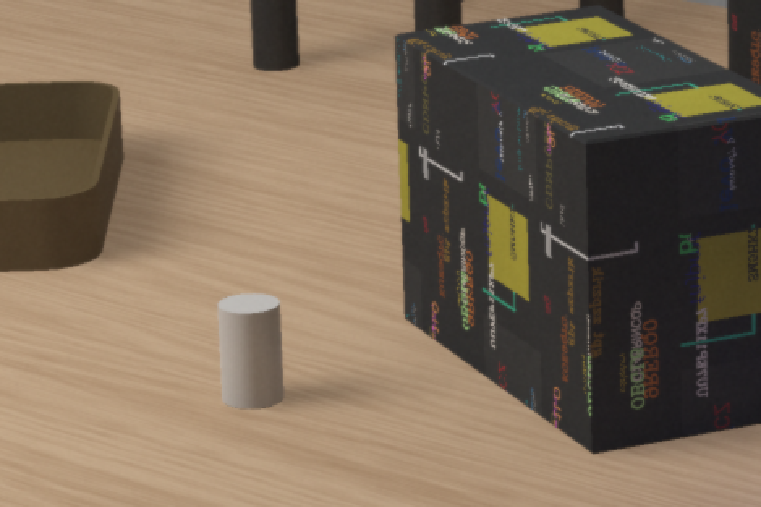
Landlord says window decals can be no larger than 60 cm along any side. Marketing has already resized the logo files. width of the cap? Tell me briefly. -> Width-wise, the cap comes in at 1.6 cm.
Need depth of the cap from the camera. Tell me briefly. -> The camera sees the cap at a depth of 112.4 cm.
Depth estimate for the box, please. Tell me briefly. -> The z-distance from the camera to the box is 106.4 cm.
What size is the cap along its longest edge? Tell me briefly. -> The longest visible dimension of the cap is 3.1 cm.
